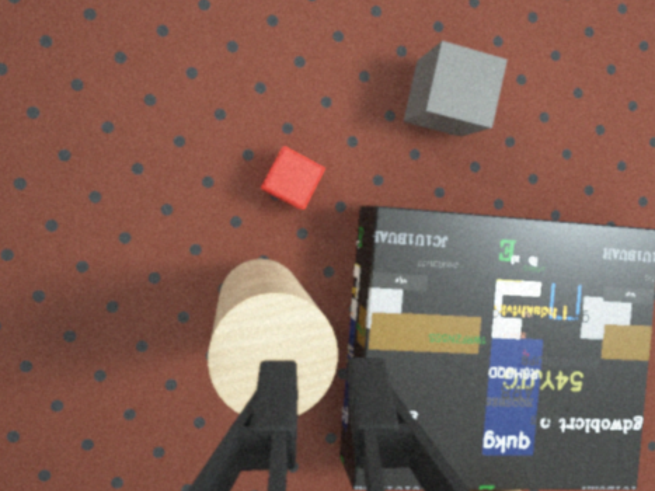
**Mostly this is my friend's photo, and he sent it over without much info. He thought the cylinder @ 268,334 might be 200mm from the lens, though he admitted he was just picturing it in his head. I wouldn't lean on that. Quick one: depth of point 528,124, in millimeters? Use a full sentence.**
Point 528,124 has a depth from the camera of 243mm.

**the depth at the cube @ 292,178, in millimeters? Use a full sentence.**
In camera coordinates, the cube @ 292,178 has a depth of 207mm.

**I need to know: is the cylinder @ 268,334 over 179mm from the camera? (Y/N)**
N

